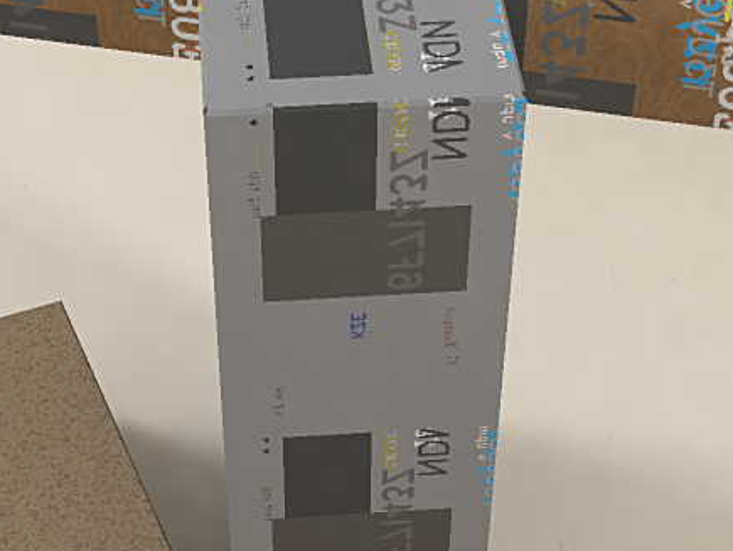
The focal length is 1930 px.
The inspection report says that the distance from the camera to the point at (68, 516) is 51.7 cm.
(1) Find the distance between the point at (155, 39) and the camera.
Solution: 79 cm.
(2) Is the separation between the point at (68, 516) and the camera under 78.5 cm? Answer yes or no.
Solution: Yes.
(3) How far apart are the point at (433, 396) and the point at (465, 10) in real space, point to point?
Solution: 8.2 cm.
